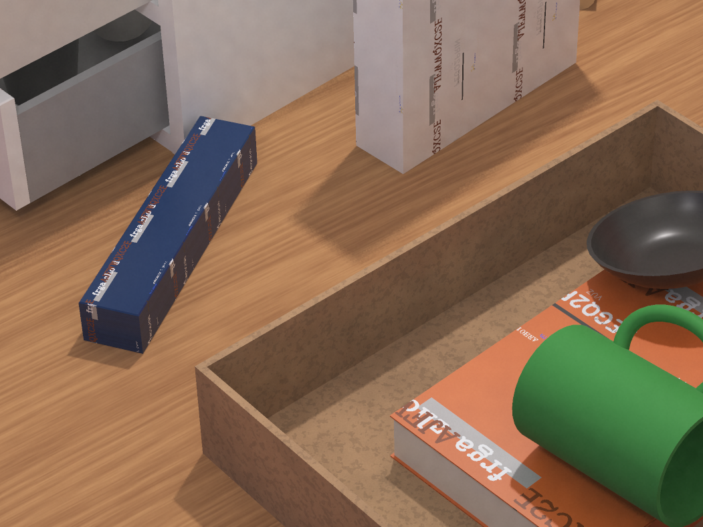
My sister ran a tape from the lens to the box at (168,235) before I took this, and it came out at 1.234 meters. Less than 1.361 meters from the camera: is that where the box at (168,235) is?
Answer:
Yes.
